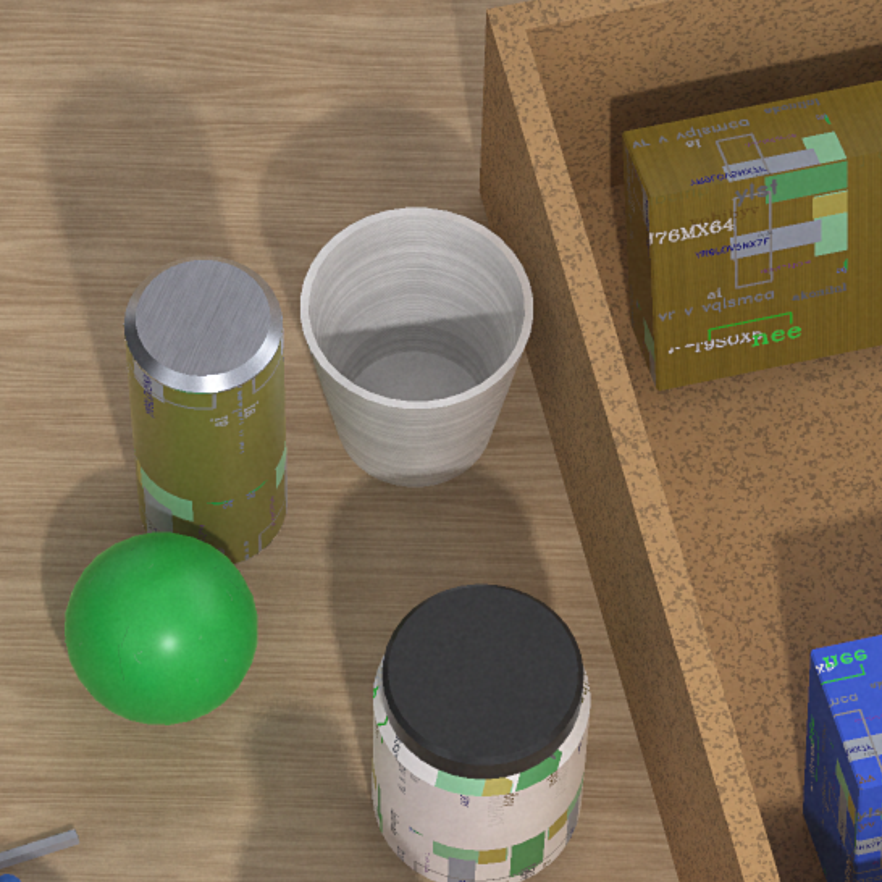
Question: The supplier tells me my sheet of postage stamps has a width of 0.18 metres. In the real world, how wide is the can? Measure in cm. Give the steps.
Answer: Depth ≈ 170.4 cm
Endpoints: (131, 412), (285, 408)
Apparent size = √((285 - 131)² + (412 - 408)²) = 154 px
Focal length ≈ 5030 px
Actual size = depth × apparent size / focal length = 170.4 × 154 / 5030 = 5.2 cm
